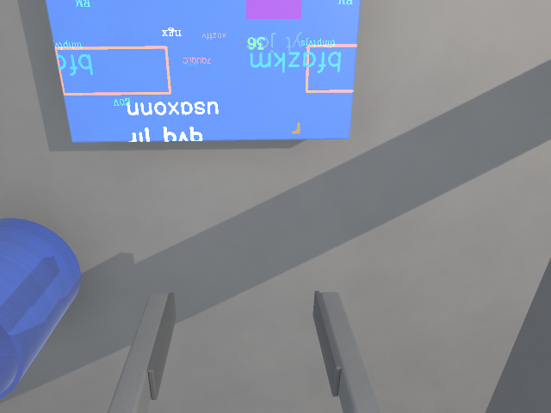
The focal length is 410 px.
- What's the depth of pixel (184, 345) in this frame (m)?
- That's 0.33 metres.
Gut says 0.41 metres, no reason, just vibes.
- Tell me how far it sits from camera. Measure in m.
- I'd estimate 0.33 metres.
